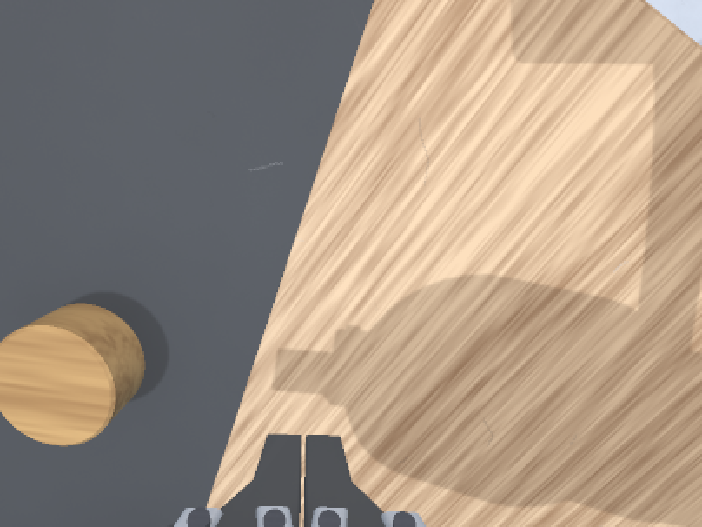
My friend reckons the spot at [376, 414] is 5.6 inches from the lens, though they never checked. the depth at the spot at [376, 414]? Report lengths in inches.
6.2 inches.

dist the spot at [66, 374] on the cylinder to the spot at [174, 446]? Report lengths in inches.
2 inches.

